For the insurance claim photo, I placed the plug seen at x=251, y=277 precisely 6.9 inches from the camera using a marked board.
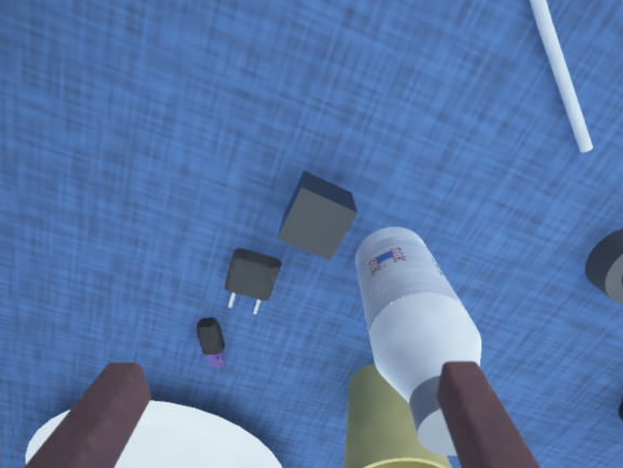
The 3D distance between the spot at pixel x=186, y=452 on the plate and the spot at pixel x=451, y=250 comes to 9.4 inches.
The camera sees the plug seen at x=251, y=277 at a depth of 6.9 inches.
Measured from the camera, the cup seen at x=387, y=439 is 6.5 inches away.
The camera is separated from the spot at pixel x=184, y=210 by 6.7 inches.
